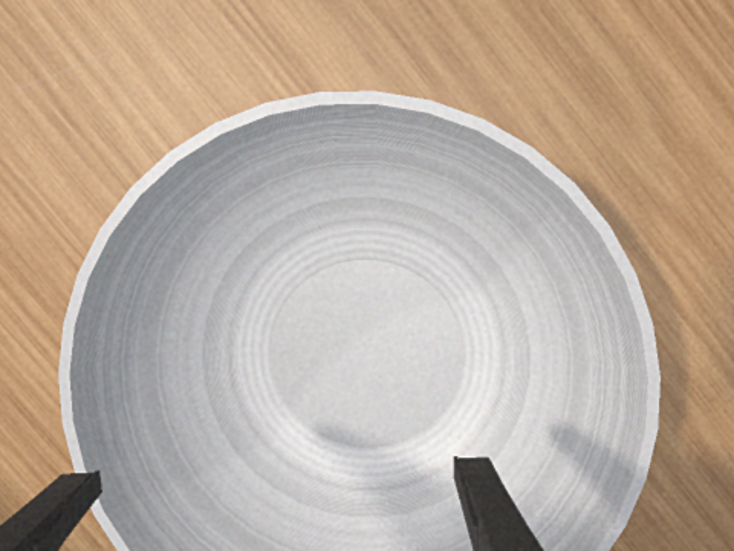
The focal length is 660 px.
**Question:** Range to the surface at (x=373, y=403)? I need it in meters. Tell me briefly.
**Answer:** Roughly 0.219 m.

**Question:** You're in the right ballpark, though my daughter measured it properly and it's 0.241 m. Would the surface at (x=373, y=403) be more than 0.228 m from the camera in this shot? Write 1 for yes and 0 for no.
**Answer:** 1

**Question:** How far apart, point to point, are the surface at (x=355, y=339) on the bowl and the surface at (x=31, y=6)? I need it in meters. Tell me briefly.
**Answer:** 0.164 m

